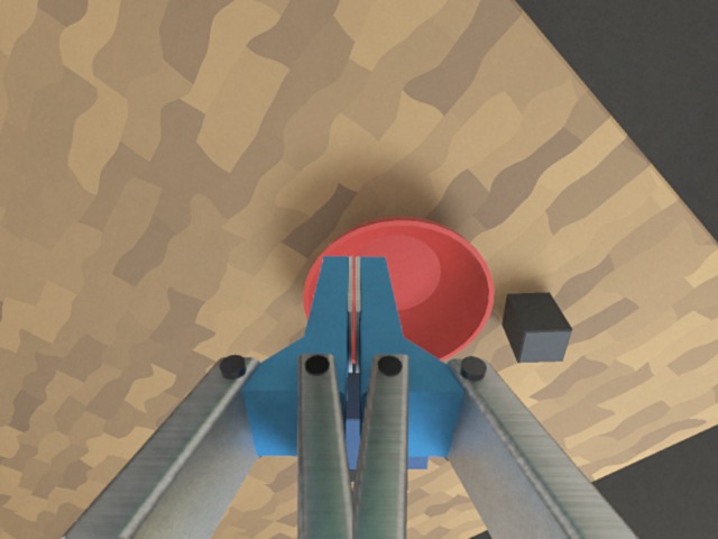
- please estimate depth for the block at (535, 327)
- 0.259 m
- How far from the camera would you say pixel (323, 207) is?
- 0.255 m
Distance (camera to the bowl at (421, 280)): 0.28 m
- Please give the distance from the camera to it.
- 0.28 m
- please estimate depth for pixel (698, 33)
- 0.798 m
